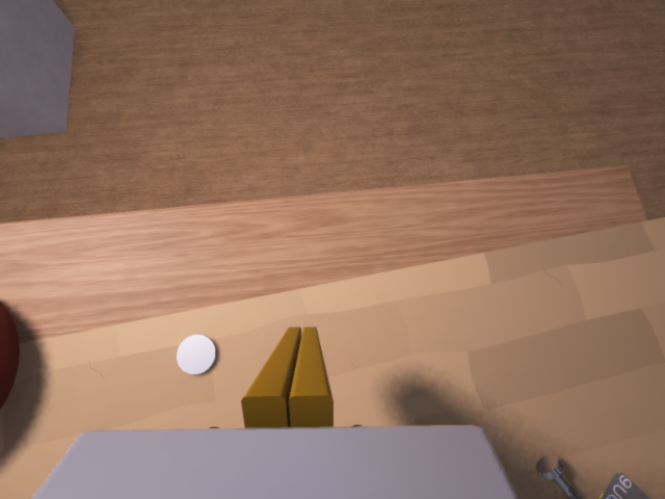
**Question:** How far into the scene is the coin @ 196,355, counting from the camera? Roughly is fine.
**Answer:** about 18 centimeters

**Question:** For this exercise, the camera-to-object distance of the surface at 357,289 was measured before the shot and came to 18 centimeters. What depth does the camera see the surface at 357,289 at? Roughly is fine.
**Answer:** 18 centimeters

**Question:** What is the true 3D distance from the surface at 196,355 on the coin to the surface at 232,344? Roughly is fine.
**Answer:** about 2 centimeters

